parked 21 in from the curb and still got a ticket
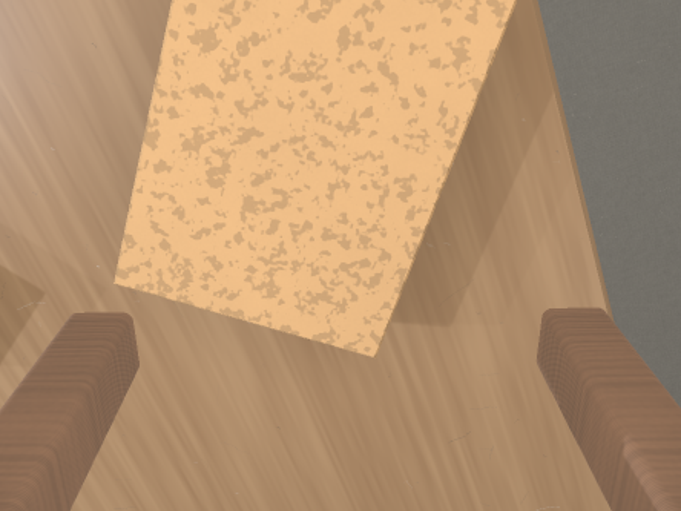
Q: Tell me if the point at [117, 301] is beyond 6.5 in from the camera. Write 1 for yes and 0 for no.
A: 1
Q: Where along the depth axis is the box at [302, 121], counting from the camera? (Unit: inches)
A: 7.2 in
